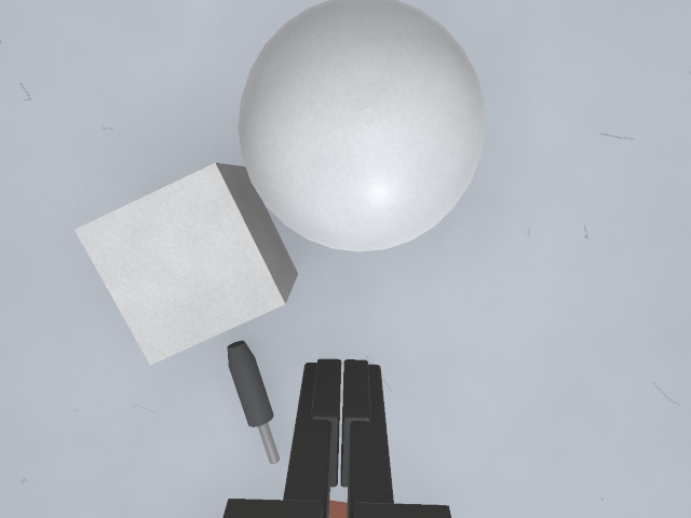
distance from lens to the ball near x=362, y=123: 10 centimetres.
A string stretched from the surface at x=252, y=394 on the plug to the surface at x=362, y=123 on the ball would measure 11.1 centimetres.
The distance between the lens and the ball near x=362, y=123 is 10 centimetres.
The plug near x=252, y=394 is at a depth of 17.1 centimetres.
